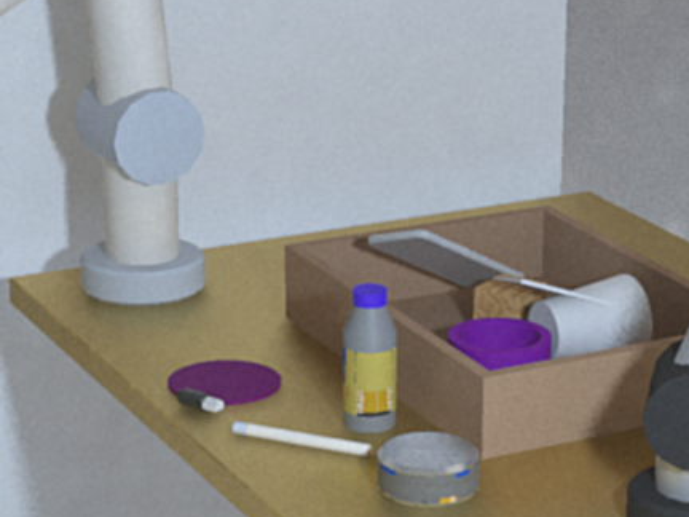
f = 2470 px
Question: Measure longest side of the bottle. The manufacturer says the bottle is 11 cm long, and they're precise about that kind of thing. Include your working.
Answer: True size = 11.0 cm, as given
Answer: 11.0 cm
